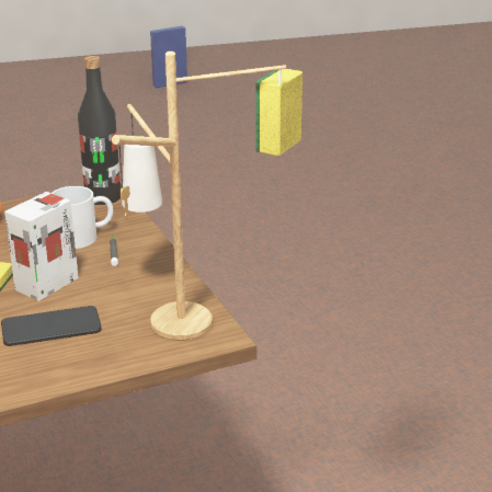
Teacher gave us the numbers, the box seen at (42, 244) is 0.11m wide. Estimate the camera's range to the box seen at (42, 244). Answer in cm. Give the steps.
Real span = 11.0 cm (your figure)
Edge pixels: (9, 250), (73, 242)
Span in the image = sqrt((73 - 9)^2 + (250 - 242)^2) = 64 px
Focal length ≈ 1000 px
Depth = focal length * real span / span in the image = 1000 * 11.0 / 64 = 171.9 cm
